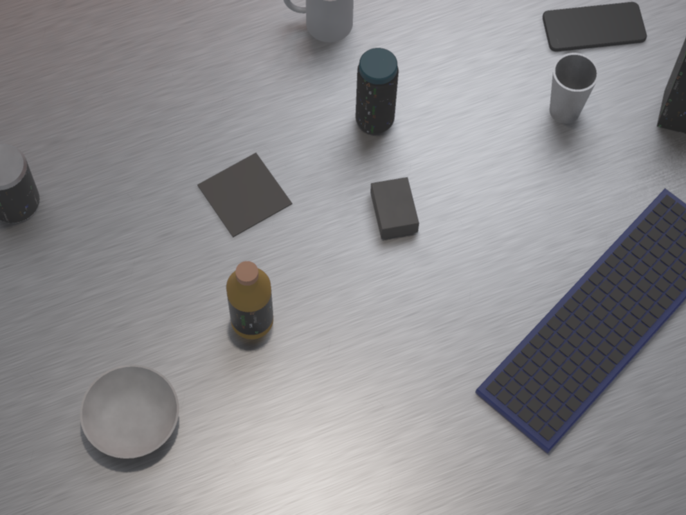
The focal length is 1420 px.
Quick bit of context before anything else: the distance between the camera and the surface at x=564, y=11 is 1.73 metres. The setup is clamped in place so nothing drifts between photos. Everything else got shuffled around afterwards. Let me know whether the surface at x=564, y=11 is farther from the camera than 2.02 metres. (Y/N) N
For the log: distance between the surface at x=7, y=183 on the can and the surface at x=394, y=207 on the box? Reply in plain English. 0.42 metres
